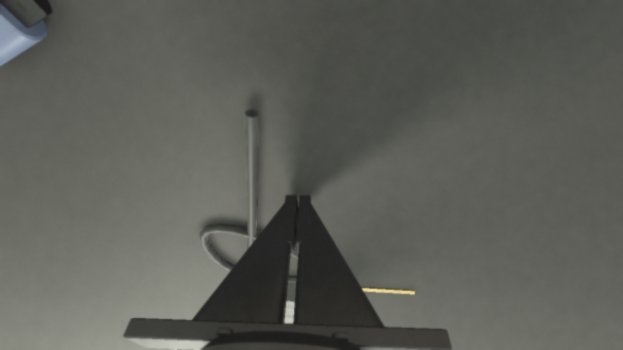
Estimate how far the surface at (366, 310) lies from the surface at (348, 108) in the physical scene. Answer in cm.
7.1
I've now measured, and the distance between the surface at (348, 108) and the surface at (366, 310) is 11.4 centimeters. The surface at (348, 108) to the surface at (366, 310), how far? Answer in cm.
11.4
